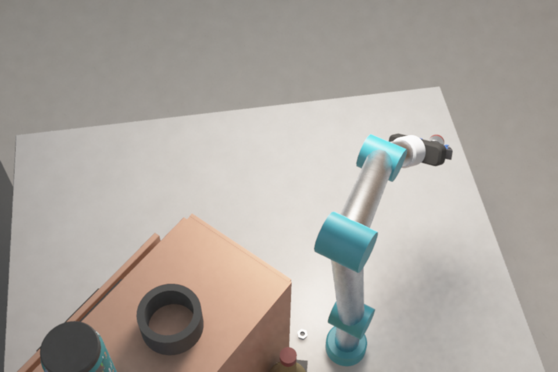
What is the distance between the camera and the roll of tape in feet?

Close to 4 ft.

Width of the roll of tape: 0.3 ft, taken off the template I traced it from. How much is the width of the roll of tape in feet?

From what you told me, 0.3 ft.

